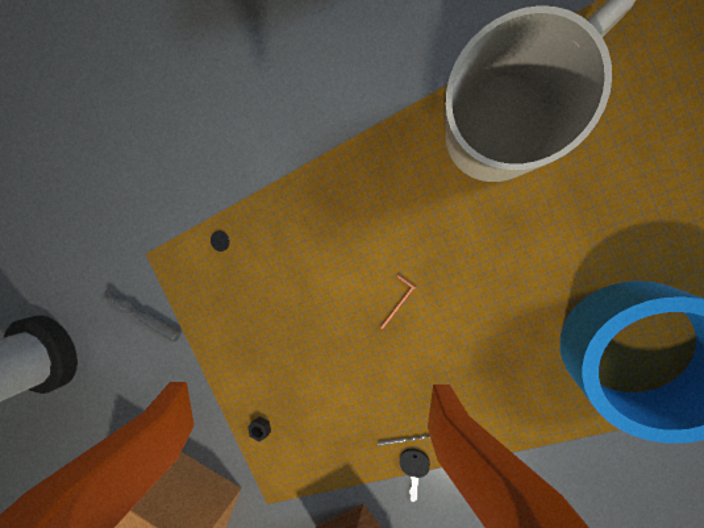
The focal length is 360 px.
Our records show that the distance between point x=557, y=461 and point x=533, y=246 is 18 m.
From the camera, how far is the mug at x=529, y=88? roughly 25.5 cm
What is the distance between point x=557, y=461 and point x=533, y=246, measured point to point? About 17.8 cm, going by the photo. Is 18 m a typo?
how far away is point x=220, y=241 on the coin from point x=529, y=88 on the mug roughly 27.5 cm
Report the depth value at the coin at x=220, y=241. roughly 33.4 cm
